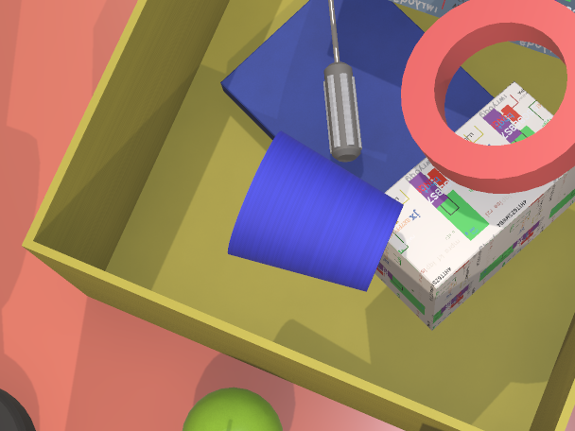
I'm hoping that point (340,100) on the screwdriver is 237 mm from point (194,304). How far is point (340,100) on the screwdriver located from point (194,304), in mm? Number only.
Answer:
163
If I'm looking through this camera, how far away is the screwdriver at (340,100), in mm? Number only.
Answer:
878
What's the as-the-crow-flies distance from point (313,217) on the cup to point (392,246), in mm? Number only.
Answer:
71
